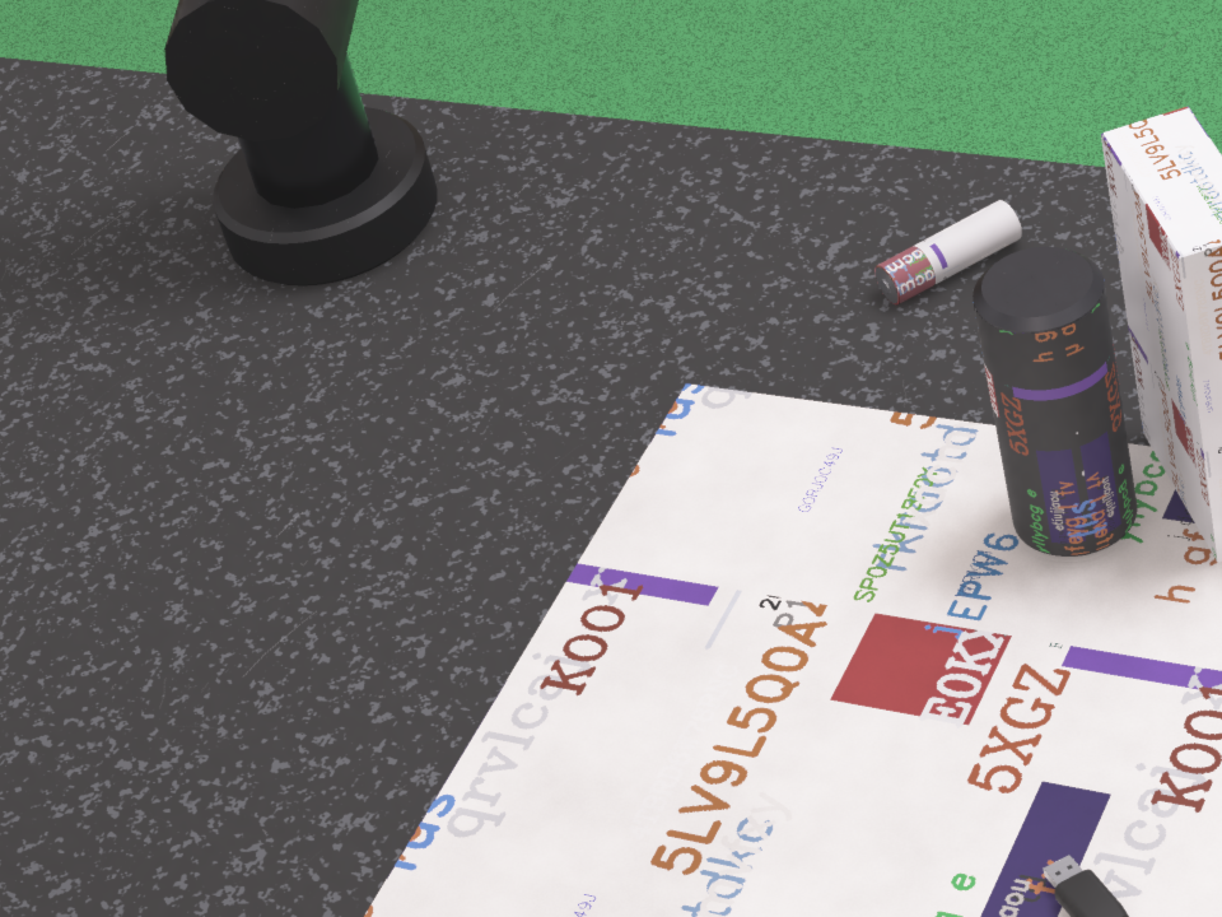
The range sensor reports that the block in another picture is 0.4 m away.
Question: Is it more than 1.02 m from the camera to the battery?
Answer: Yep

